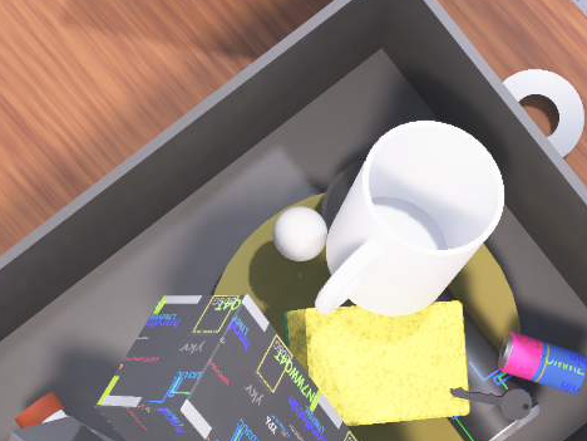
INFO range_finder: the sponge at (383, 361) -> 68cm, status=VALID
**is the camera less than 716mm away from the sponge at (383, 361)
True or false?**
True

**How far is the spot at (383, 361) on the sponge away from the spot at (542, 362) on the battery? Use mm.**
93

